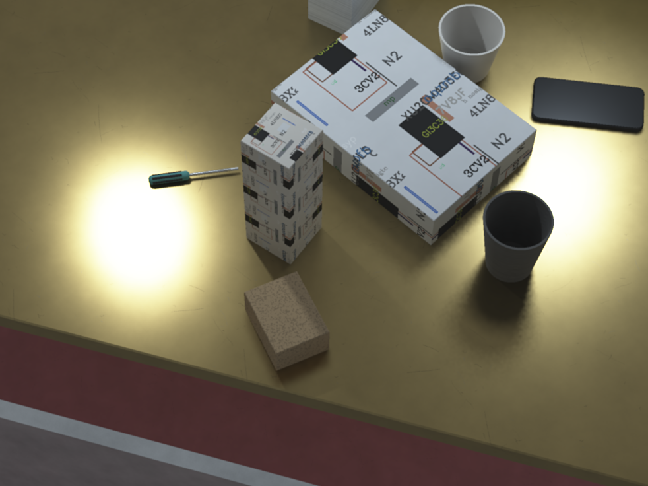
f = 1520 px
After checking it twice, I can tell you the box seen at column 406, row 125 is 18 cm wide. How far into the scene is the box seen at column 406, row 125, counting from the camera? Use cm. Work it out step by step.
True size = 18.0 cm (as stated)
Edges: (353, 182), (448, 64)
Size in the image = √((448 − 353)² + (182 − 64)²) = 151 px
Distance from the camera = focal length × true size ÷ size in the image = 1520 × 18.0 ÷ 151 = 181.2 cm
